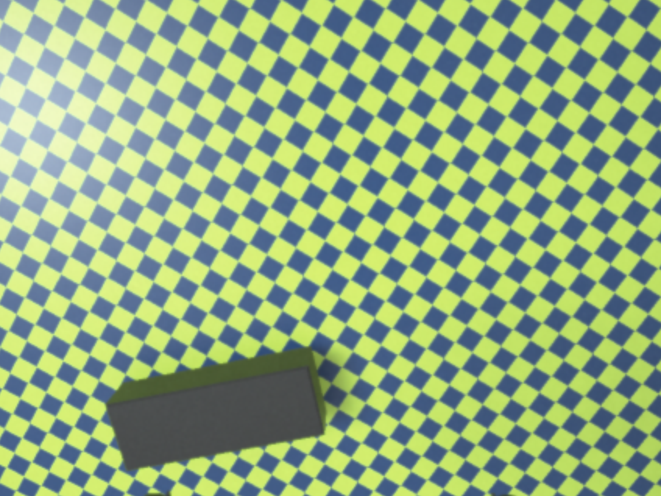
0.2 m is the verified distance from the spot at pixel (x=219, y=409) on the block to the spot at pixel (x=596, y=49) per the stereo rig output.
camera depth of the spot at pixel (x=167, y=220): 0.264 m
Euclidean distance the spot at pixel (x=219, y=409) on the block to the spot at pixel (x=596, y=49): 0.2 m
